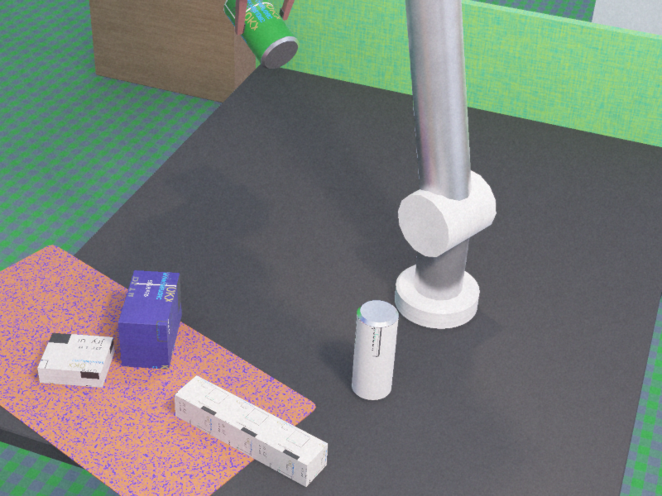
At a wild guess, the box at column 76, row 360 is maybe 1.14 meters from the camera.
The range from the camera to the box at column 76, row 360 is 1.45 meters.
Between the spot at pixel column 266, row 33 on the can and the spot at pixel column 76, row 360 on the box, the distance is 0.55 meters.
